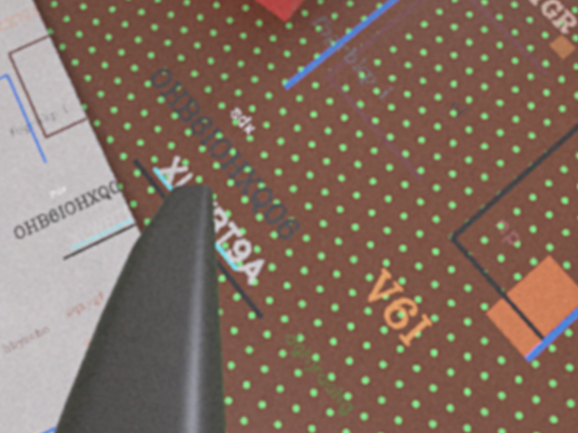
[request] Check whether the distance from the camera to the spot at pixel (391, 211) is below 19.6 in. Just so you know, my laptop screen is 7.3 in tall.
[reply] Yes
